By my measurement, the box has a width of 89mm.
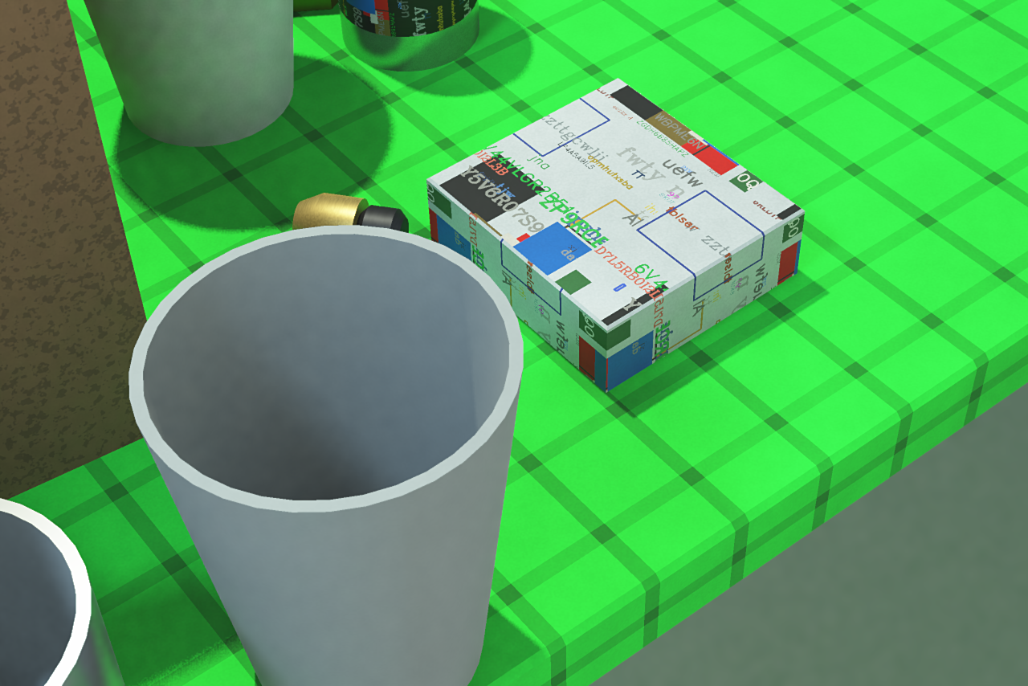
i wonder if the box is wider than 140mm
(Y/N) N.
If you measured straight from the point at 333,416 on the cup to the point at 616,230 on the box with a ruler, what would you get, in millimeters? Roughly 121mm.
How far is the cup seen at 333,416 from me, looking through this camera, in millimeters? Roughly 436mm.
